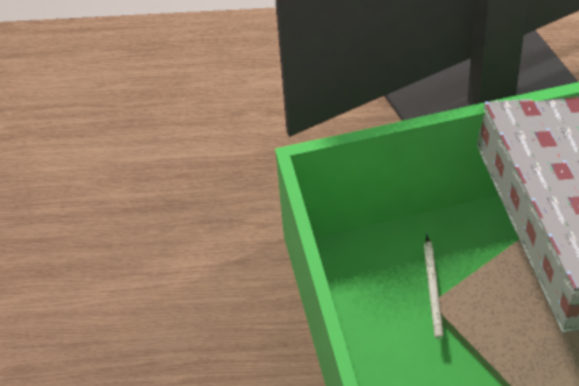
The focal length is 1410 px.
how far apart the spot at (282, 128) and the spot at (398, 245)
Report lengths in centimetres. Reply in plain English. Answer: Going straight from the spot at (282, 128) to the spot at (398, 245) covers 22 centimetres.
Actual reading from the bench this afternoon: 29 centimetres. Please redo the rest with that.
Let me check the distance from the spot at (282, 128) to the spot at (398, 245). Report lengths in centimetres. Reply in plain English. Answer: Going straight from the spot at (282, 128) to the spot at (398, 245) covers 29 centimetres.
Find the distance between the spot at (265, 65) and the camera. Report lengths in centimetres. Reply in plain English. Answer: The depth of the spot at (265, 65) is 233 centimetres.
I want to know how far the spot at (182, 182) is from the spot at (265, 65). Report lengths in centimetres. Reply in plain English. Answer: The Euclidean distance from the spot at (182, 182) to the spot at (265, 65) measures 26 centimetres.
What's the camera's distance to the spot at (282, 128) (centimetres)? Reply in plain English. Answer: The spot at (282, 128) is at a depth of 226 centimetres.
